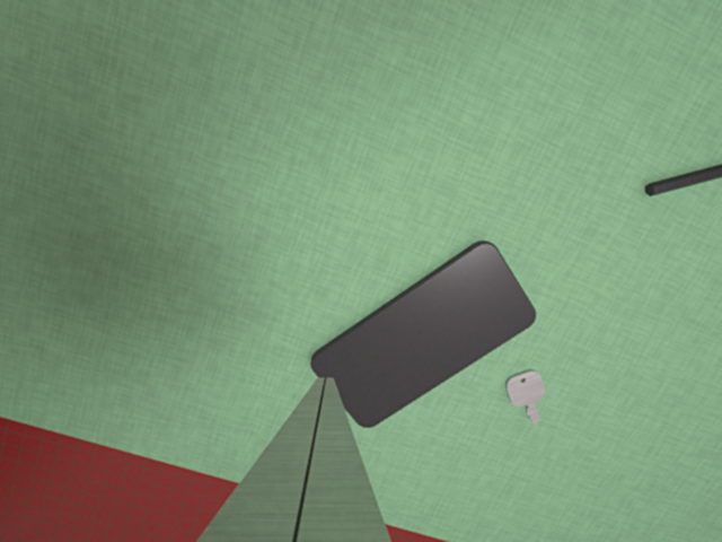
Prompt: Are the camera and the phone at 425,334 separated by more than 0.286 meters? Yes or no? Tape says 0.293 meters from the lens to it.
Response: Yes.

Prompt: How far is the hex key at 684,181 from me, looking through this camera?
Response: About 0.272 meters.

